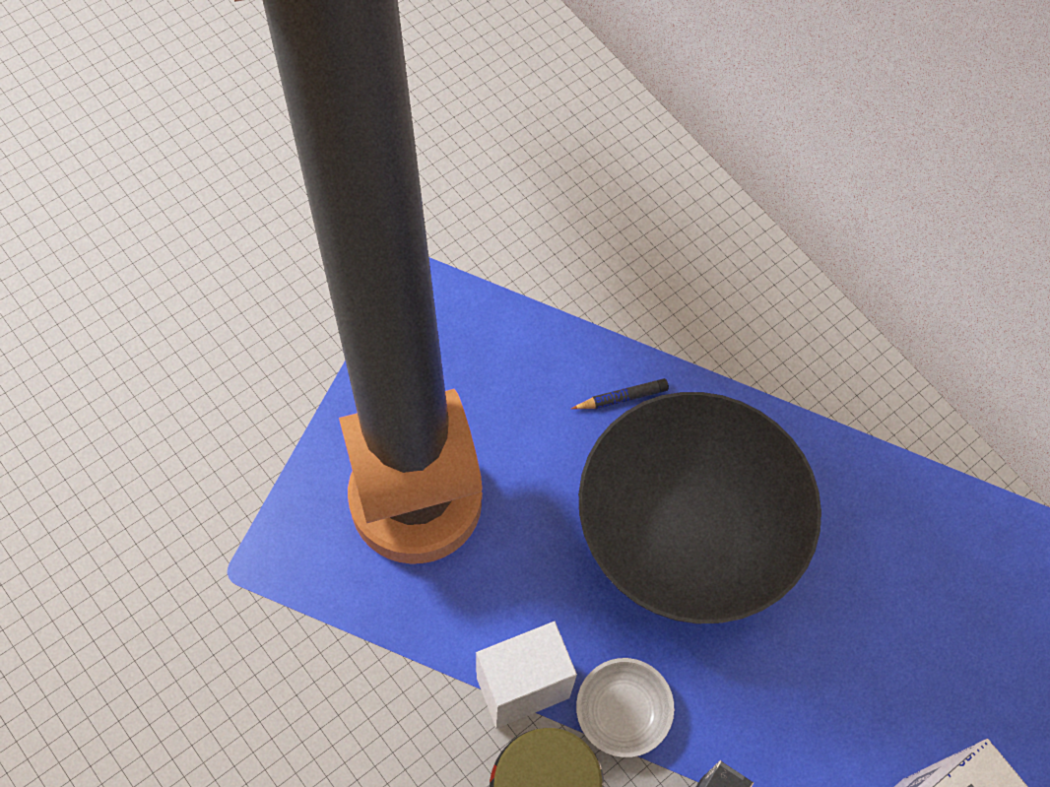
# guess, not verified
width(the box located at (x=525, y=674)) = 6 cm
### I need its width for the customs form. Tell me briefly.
Looks like 6.7 cm.

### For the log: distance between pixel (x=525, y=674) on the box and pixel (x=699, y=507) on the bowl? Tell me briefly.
Roughly 23.5 cm.

